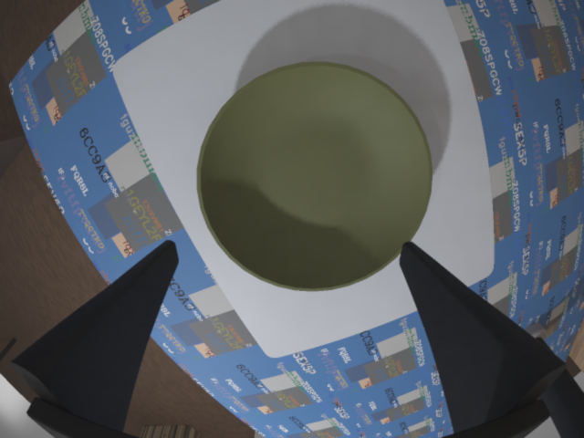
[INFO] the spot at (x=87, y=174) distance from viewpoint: 21.4 centimeters
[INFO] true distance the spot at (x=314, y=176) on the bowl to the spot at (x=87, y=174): 21.3 centimeters
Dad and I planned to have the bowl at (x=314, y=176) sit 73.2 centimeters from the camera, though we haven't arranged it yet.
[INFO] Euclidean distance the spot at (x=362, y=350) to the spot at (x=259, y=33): 34.2 centimeters
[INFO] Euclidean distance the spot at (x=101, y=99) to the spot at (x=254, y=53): 14 centimeters
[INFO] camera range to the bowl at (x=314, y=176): 21.8 centimeters
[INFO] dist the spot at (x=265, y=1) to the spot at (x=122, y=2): 12.8 centimeters
